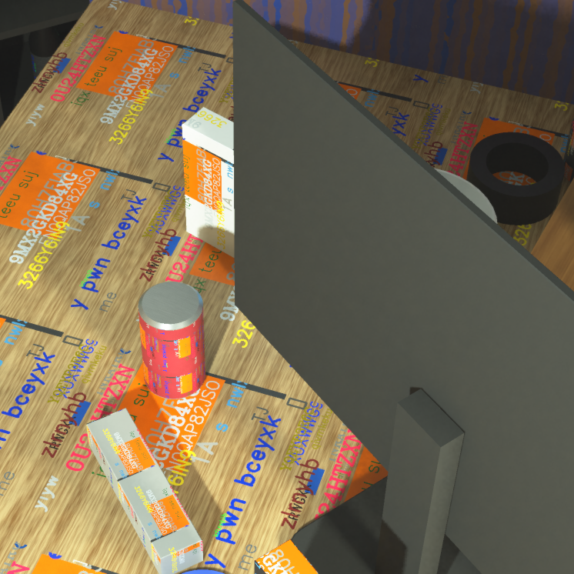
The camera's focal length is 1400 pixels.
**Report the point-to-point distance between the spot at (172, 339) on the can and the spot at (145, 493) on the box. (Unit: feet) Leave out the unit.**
0.5

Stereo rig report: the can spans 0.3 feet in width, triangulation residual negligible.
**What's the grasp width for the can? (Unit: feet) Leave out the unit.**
0.3

